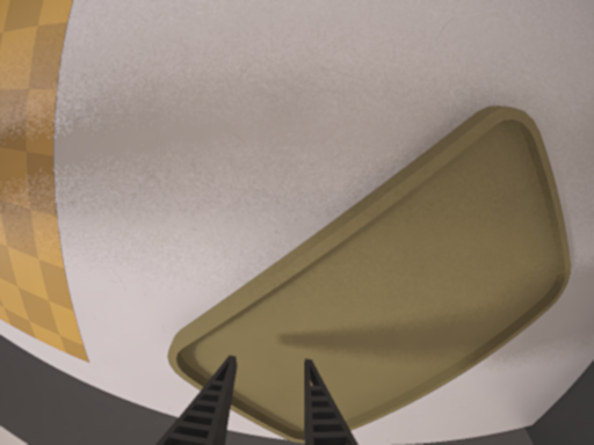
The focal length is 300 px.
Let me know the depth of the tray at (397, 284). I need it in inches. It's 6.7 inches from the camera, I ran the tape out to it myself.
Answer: 6.7 inches
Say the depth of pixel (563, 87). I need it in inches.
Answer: ~4.9 inches
